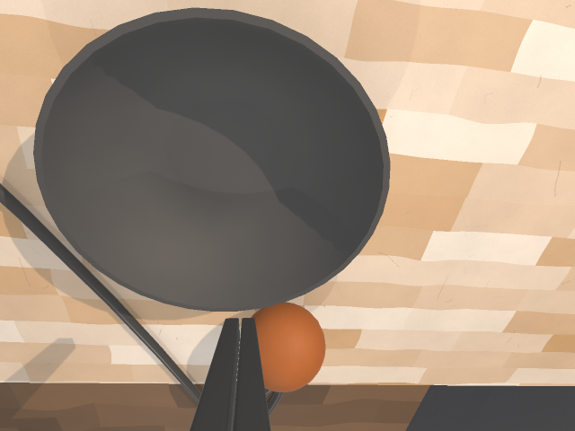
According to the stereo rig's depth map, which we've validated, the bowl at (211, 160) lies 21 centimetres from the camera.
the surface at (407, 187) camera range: 23.3 centimetres
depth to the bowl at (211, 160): 21 centimetres
